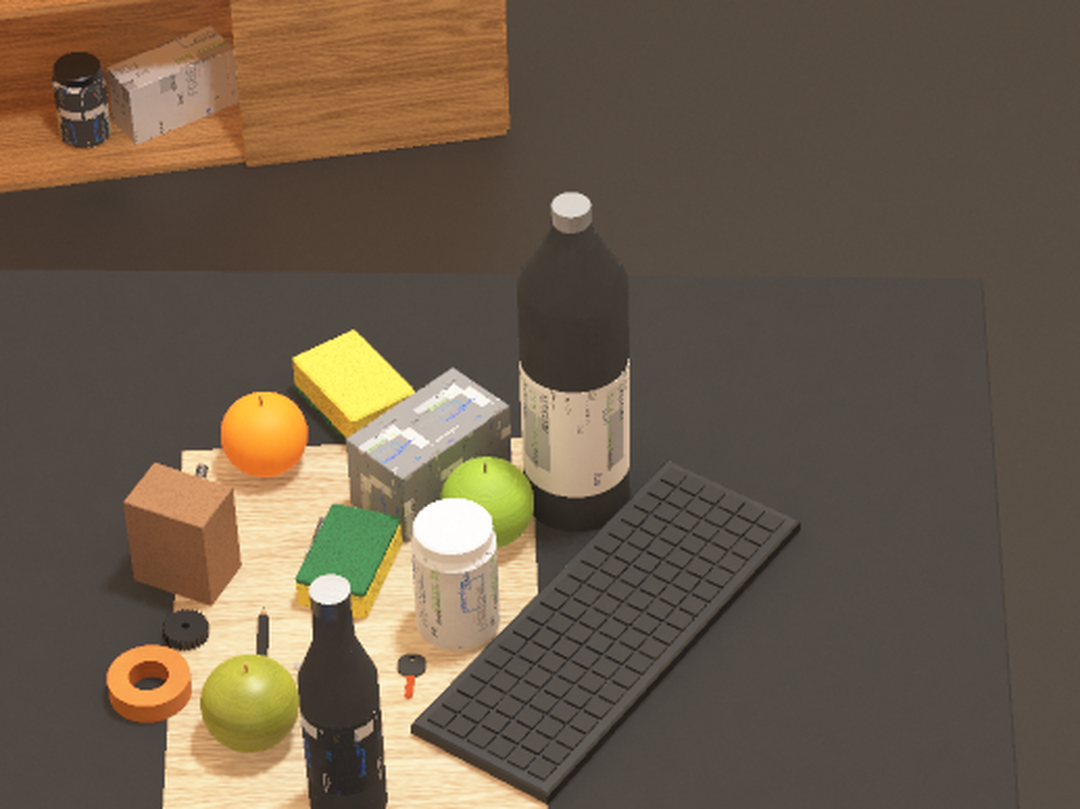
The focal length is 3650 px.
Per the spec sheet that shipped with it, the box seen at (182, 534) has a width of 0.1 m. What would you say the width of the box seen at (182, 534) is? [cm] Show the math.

Real size: about 10.0 cm, as given
Answer: 10.0 cm
